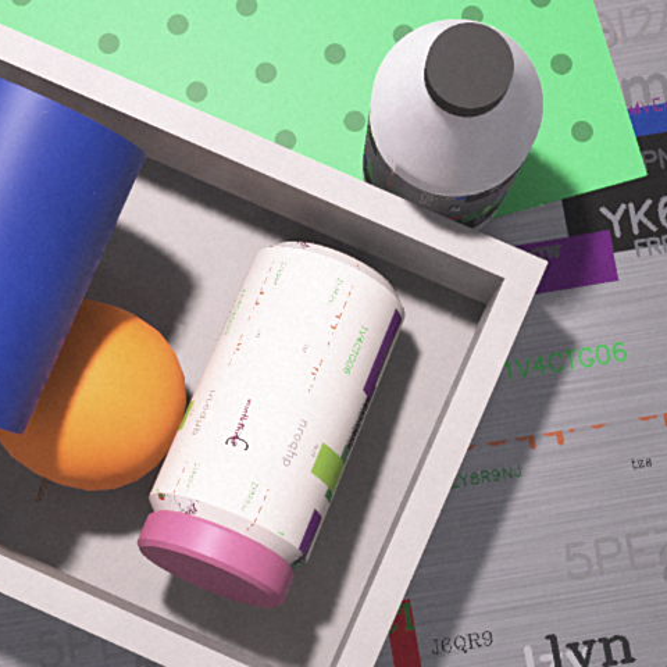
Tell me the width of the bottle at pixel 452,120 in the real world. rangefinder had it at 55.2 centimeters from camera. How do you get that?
Depth ≈ 55.2 cm (given)
Edges: (373, 80), (530, 148)
Apparent size = √((530 - 373)² + (148 - 80)²) = 171 px
Focal length ≈ 1850 px
Physical size = depth · apparent size / focal length = 55.2 · 171 / 1850 = 5.1 cm
